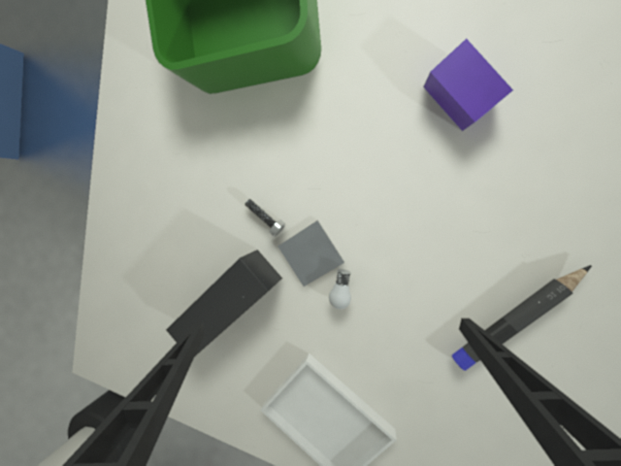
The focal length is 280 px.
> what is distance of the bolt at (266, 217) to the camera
28.7 cm
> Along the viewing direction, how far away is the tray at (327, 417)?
31.4 cm
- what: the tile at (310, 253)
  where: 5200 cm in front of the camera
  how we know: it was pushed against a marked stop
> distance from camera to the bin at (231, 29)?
28 cm
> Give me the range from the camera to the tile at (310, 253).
It looks closer to 29.1 cm, so I'd double-check that 5200 cm.
